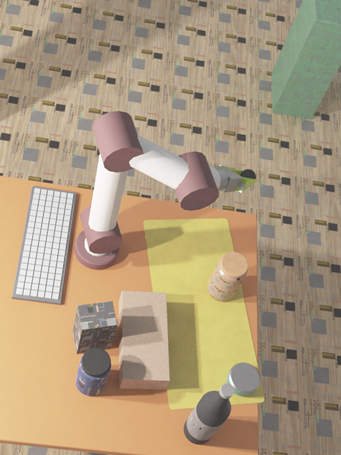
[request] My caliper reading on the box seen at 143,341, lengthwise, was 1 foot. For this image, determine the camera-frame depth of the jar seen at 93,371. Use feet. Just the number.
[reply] 7.2
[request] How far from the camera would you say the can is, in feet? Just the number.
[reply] 7.9
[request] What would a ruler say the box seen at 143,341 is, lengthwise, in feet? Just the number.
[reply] 1
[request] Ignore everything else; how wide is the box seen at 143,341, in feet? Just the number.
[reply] 0.5
